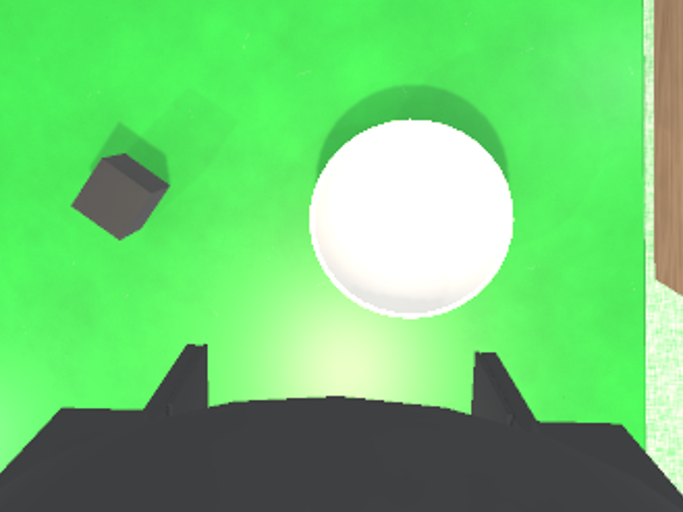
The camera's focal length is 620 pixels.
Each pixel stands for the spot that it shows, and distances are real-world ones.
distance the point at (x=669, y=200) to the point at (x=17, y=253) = 108.8 cm
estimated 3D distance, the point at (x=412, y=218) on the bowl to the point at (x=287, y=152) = 10 cm
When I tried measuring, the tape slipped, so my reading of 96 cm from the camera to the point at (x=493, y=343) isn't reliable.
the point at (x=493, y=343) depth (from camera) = 46.1 cm
